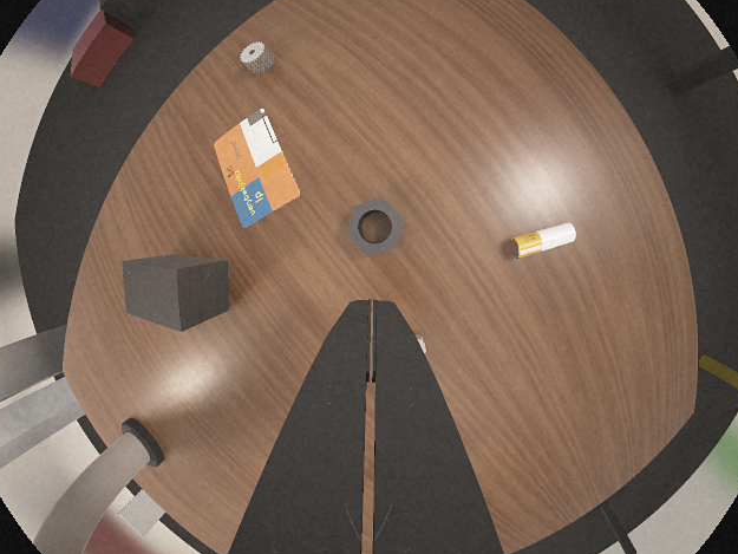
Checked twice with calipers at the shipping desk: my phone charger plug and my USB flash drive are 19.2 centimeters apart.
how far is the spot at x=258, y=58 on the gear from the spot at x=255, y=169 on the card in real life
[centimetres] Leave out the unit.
9.6

